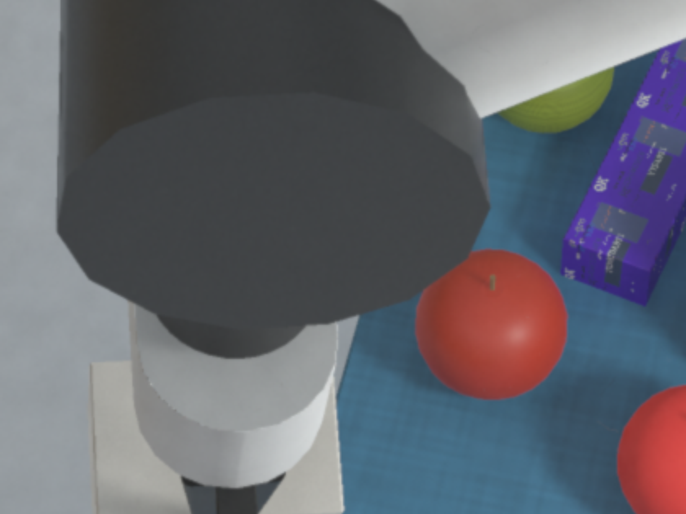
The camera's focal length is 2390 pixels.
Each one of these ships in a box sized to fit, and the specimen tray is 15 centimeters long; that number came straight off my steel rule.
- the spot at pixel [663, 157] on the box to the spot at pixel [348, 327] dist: 71.8 centimeters
